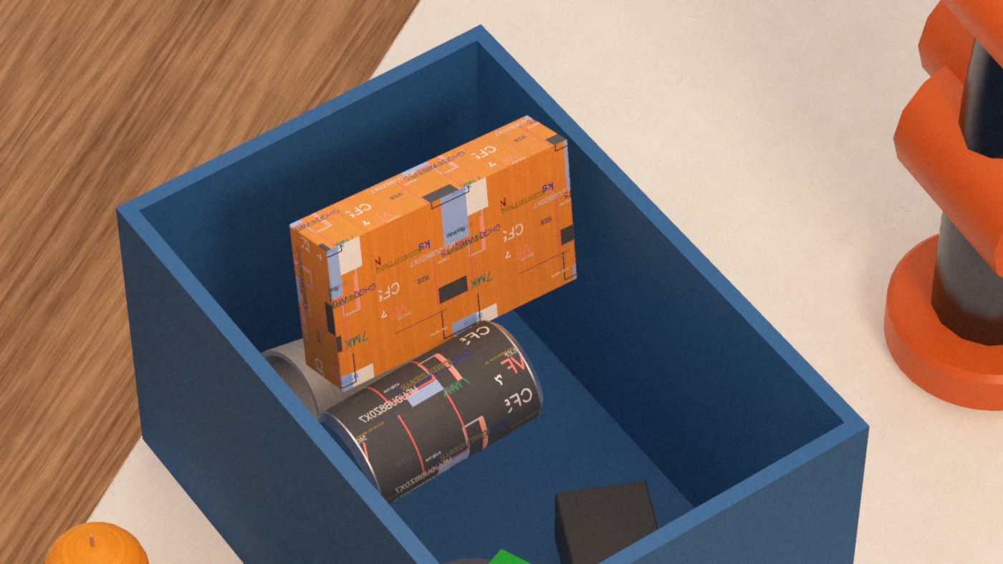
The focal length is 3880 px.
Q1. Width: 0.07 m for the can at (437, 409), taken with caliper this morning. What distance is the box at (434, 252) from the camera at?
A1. 2.42 m.

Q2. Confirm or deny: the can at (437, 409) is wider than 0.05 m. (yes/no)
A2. Yes

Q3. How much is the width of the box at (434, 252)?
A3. 0.11 m wide.

